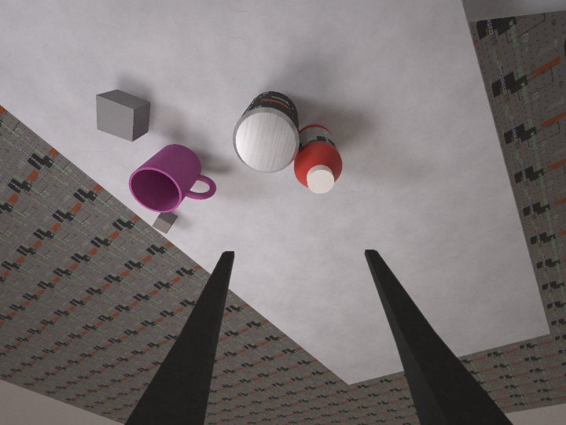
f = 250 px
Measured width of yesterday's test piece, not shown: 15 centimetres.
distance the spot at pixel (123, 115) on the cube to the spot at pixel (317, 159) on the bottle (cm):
26
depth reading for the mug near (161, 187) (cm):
40
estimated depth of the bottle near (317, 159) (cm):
29
